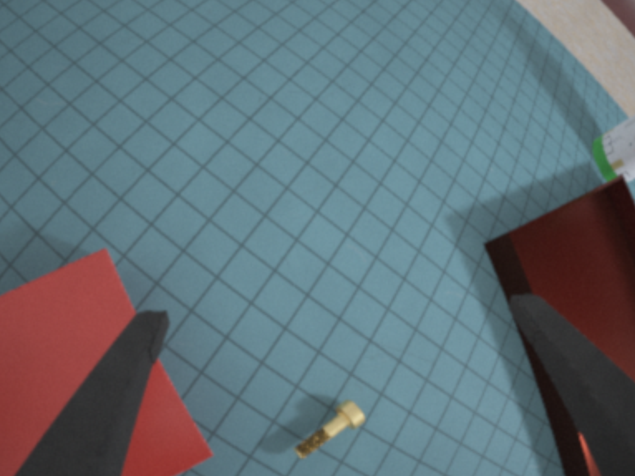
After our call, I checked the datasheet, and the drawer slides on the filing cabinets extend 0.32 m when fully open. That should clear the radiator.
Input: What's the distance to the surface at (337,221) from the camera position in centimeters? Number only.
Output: 24.2
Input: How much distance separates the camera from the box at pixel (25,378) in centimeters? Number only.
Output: 14
